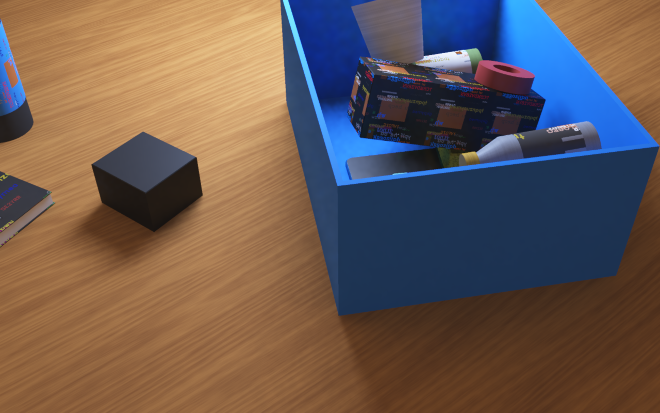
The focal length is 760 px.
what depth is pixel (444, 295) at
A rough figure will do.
30 inches

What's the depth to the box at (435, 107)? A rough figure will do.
33 inches

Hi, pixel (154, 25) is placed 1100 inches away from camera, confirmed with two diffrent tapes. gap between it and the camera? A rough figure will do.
1100 inches can't be right. It looks like about 49 inches.

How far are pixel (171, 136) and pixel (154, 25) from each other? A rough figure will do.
13 inches

